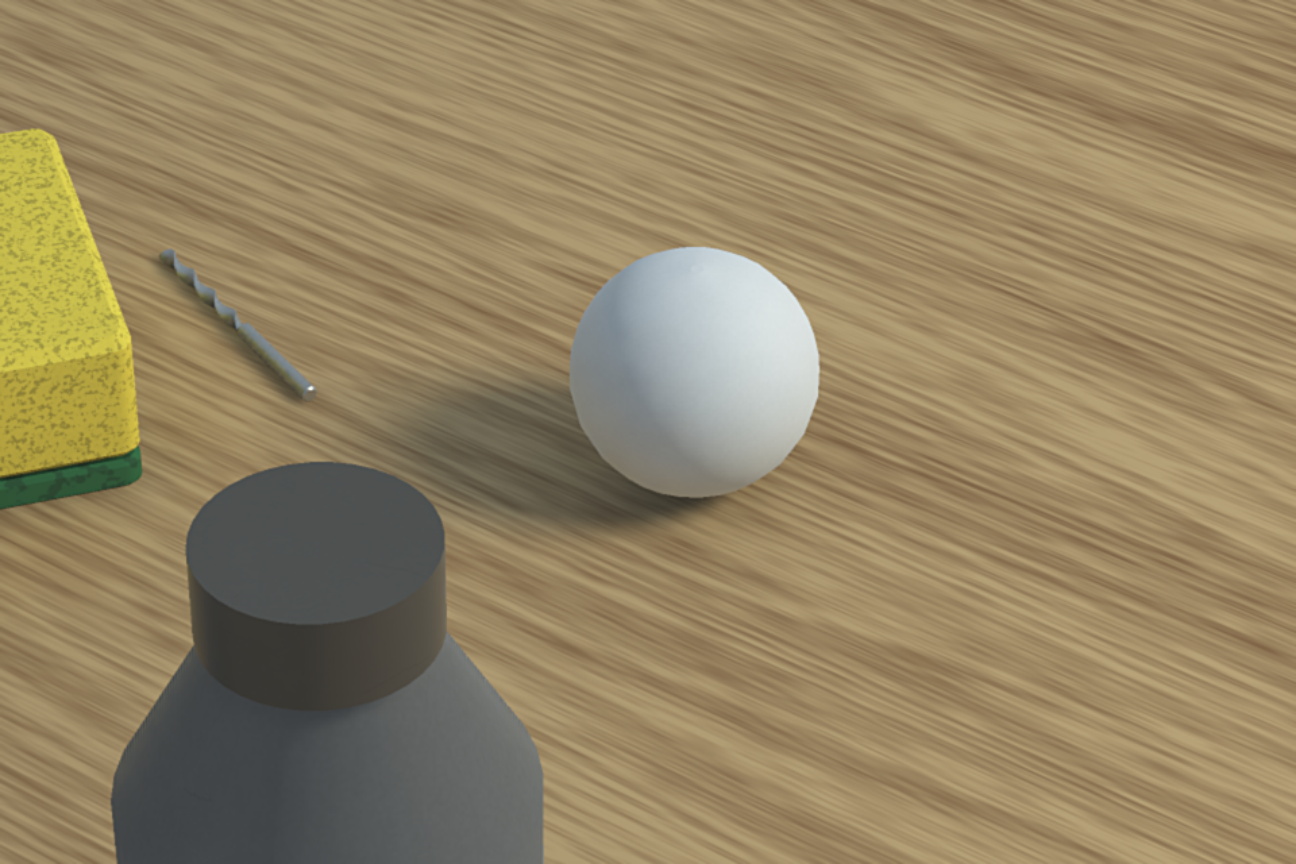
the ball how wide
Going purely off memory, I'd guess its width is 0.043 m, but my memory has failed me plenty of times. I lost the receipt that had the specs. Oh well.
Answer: 0.042 m
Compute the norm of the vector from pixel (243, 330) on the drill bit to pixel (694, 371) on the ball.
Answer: 0.102 m
